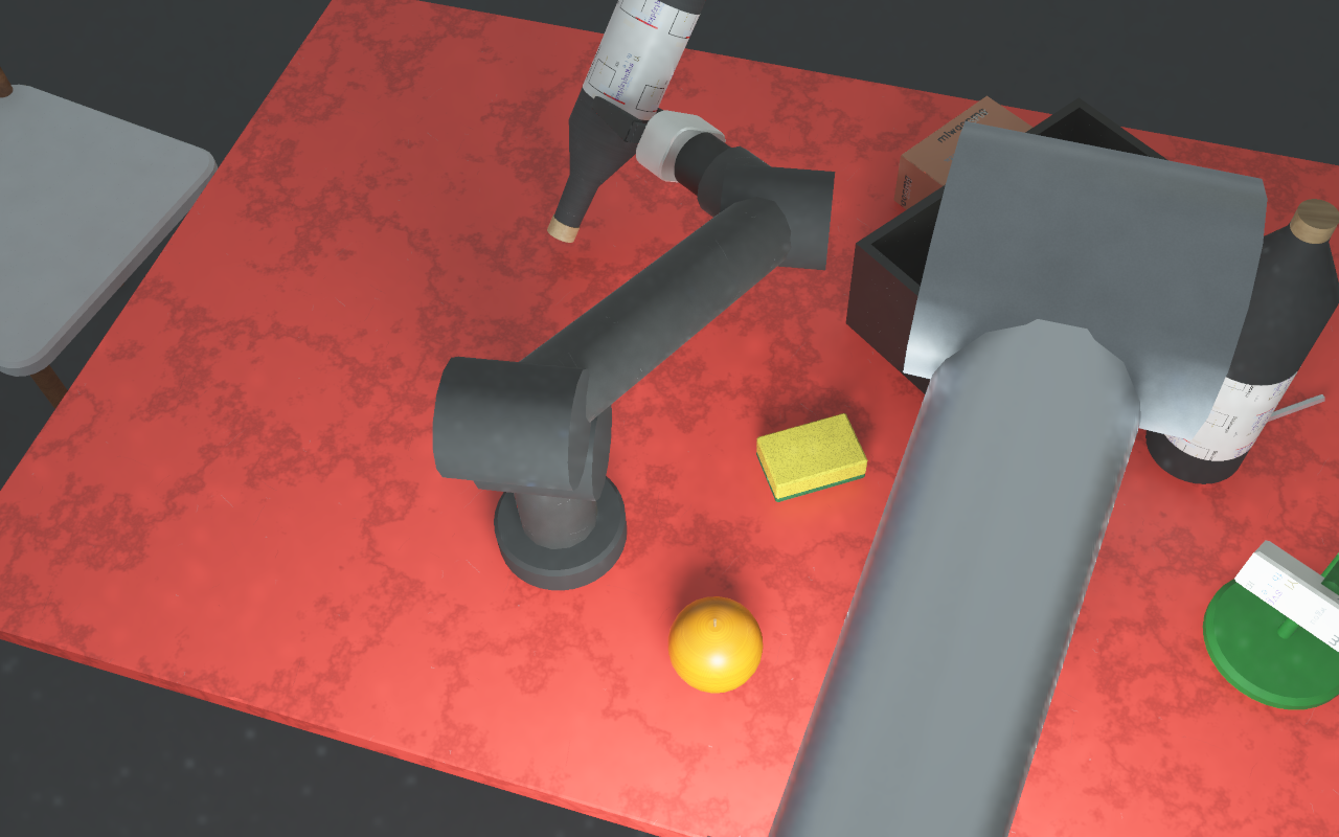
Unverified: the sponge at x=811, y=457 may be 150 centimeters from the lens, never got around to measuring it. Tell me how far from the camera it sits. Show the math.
Actual size ≈ 6.2 cm
Edge pixels: (802, 425), (821, 489)
Size in the image = √((821 − 802)² + (489 − 425)²) = 67 px
Focal length ≈ 1330 px
Depth = focal length × actual size / size in the image = 1330 × 6.2 / 67 = 123.1 cm
